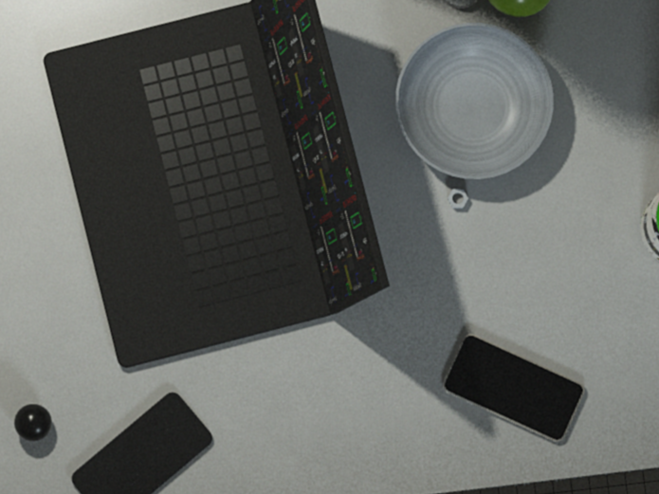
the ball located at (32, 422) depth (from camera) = 2.54 m
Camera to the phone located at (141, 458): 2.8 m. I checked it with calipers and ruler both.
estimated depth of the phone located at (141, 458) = 2.8 m
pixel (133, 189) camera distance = 2.82 m
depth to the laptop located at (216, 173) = 2.82 m
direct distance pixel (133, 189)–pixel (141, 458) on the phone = 0.31 m
